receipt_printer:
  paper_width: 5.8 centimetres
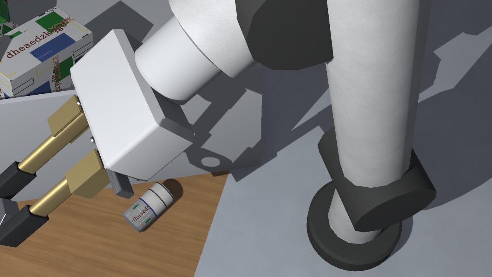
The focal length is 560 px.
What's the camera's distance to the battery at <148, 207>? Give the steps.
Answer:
Physical span ≈ 3.2 cm
Opposite edges: (139, 197), (157, 216)
Span in pixels = √((157 - 139)² + (216 - 197)²) = 26 px
Depth = focal length × physical span / span in pixels = 560 × 3.2 / 26 = 68.9 cm
